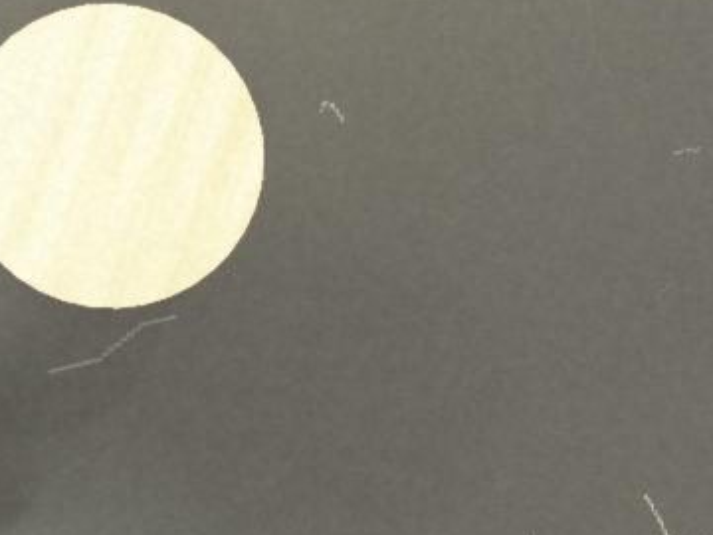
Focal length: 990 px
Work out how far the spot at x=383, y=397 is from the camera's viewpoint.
around 17.1 cm
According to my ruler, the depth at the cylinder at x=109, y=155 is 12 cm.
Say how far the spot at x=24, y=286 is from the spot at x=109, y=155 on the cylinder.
around 3.6 cm
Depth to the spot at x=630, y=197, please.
around 17.9 cm
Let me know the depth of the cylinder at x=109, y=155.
12 cm
